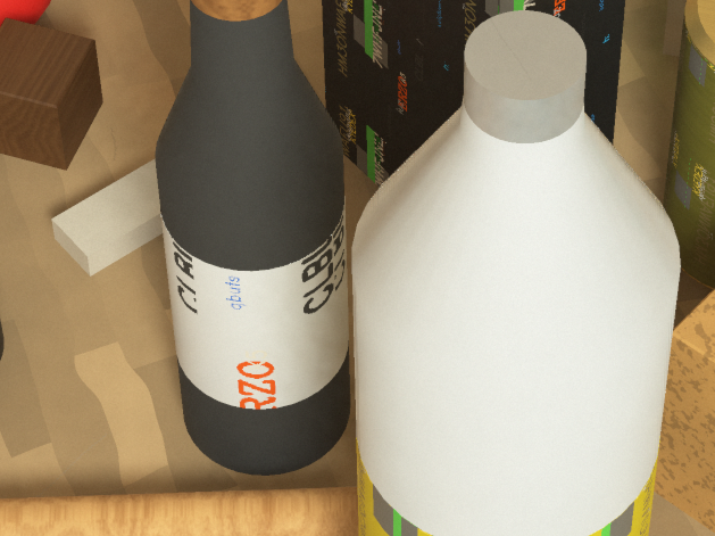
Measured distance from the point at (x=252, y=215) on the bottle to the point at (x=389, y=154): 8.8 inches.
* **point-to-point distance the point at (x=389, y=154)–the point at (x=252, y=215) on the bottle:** 8.8 inches
